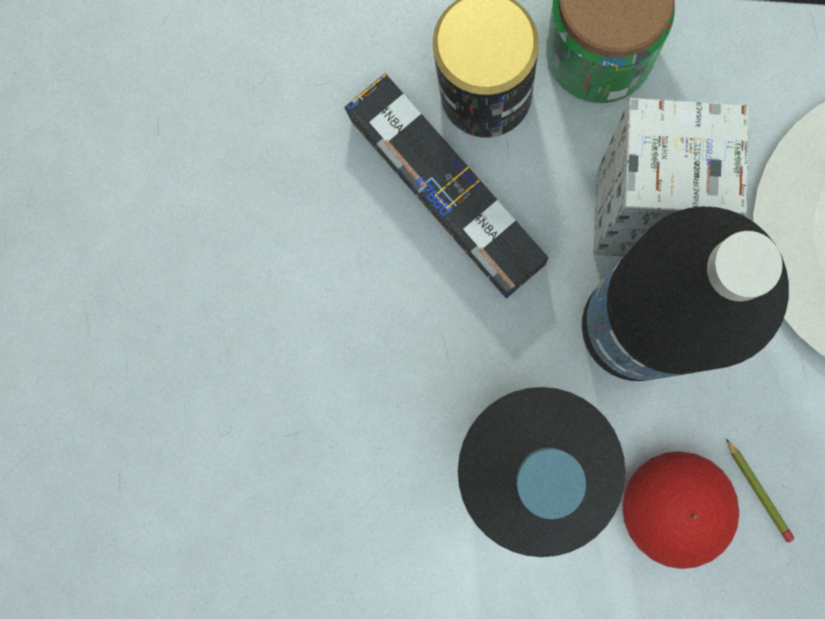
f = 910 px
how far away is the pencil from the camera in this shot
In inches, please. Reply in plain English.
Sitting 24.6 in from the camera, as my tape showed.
The pencil sits 24.6 in from the camera.
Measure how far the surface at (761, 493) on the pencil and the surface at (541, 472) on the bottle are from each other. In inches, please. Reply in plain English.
A string stretched from the surface at (761, 493) on the pencil to the surface at (541, 472) on the bottle would measure 12.7 in.
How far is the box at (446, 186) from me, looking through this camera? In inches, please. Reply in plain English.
The box at (446, 186) sits 24.3 in from the camera.
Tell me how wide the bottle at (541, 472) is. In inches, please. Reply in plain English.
The width across the bottle at (541, 472) works out to 3 in.
